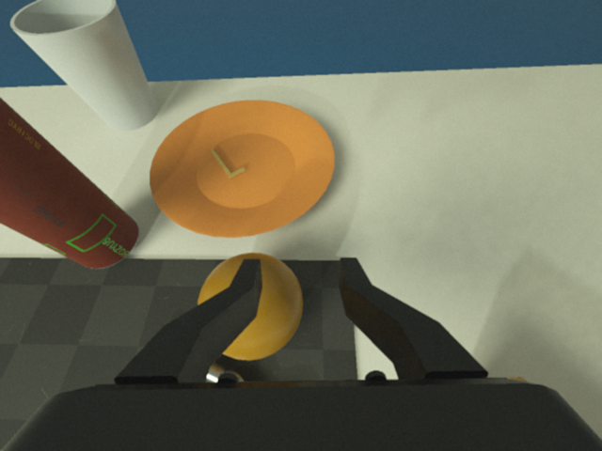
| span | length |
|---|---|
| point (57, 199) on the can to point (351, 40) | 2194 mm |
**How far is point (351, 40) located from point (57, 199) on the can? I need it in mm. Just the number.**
2194

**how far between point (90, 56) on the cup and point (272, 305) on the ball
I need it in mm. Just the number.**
304

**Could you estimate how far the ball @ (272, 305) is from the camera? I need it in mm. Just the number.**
161

